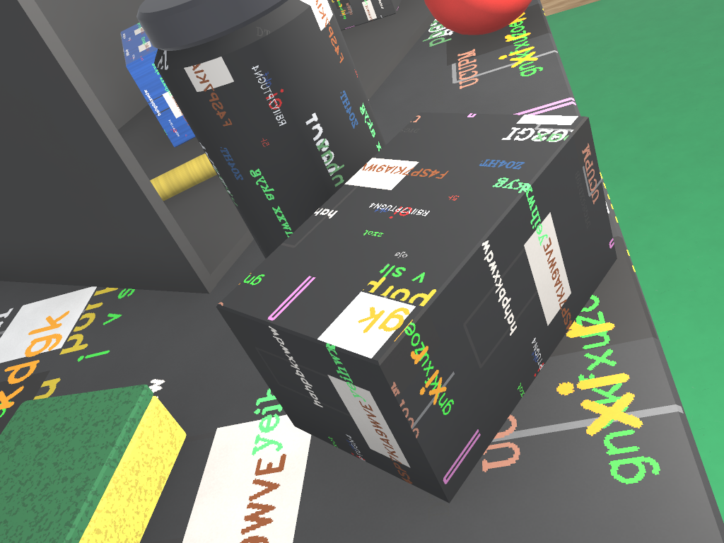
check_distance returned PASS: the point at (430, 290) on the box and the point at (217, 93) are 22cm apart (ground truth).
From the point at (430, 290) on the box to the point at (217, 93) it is 22cm.
